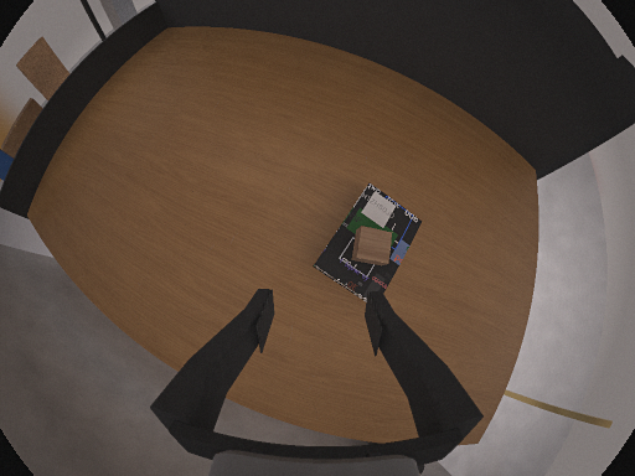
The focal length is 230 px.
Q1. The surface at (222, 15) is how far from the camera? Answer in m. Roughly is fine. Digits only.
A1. 0.48

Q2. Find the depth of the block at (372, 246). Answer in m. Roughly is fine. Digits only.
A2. 0.35

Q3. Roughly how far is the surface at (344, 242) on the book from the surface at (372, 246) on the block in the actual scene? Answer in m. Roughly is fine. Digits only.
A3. 0.05

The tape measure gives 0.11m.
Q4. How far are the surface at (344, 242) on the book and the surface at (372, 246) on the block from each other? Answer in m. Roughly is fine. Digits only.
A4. 0.11

